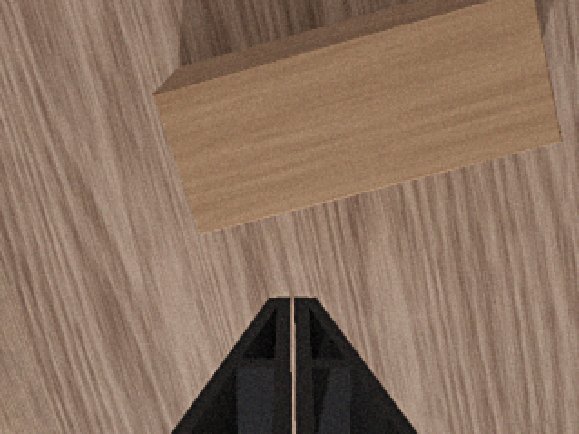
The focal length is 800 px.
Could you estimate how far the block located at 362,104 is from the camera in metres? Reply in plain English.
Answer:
In camera coordinates, the block located at 362,104 has a depth of 0.276 metres.
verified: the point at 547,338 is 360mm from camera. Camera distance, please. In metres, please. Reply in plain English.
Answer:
The range from the camera to the point at 547,338 is 0.36 metres.
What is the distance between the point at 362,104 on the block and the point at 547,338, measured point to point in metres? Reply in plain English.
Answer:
In the real scene, the point at 362,104 on the block and the point at 547,338 are separated by 0.156 metres, point to point.
